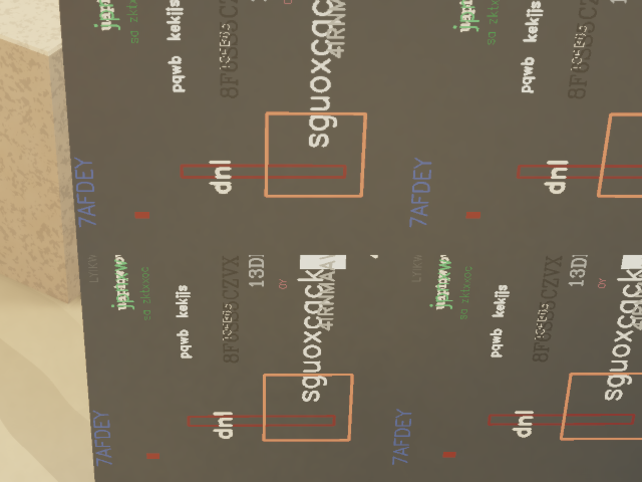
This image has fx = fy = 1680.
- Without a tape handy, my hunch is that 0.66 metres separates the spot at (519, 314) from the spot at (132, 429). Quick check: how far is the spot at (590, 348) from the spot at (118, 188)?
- Roughly 0.101 metres
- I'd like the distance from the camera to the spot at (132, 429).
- Roughly 0.348 metres
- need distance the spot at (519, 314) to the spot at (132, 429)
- Roughly 0.083 metres
